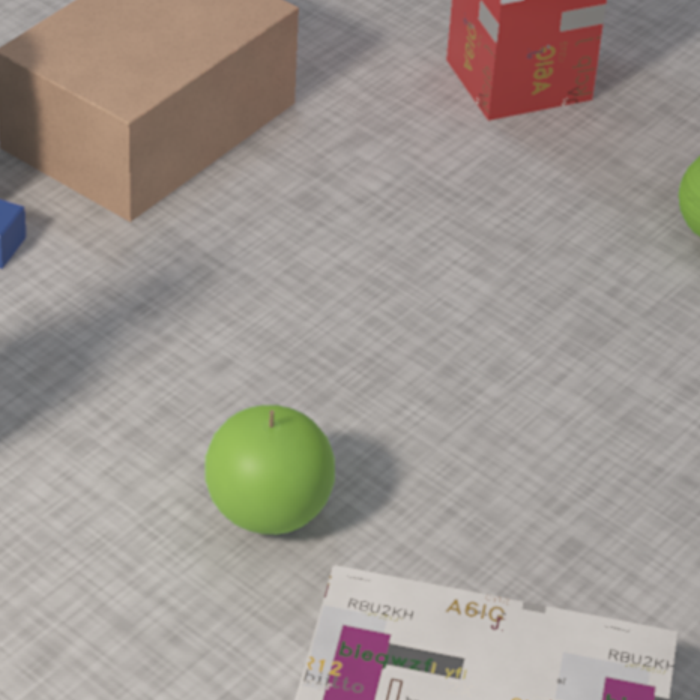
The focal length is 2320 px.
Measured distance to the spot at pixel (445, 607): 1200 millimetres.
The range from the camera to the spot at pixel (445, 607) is 1200 millimetres.
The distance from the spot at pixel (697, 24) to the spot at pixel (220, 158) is 375 millimetres.
